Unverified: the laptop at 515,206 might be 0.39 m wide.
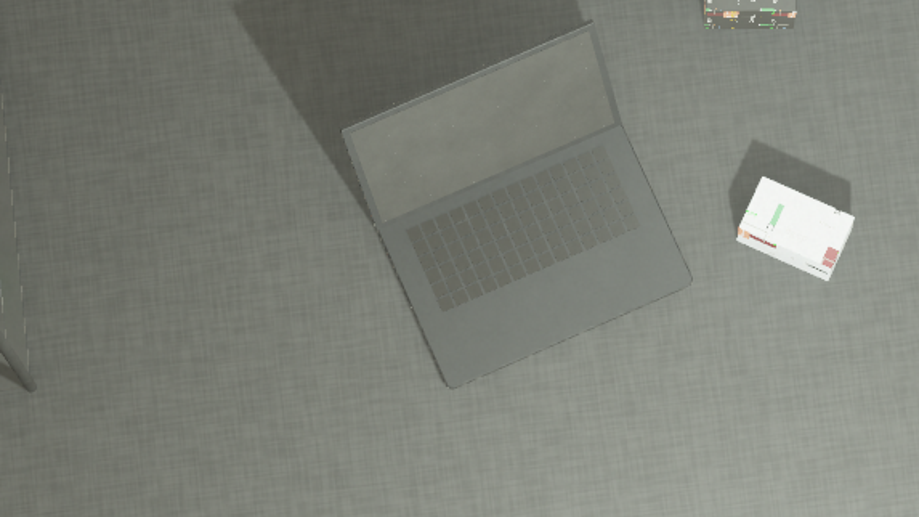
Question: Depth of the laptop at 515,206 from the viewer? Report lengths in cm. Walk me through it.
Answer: Physical span ≈ 32.7 cm
Edges: (390, 260), (636, 155)
Span in the image = √((636 - 390)² + (260 - 155)²) = 267 px
Focal length ≈ 4280 px
Depth = focal length · physical span / span in the image = 4280 · 32.7 / 267 = 524.2 cm
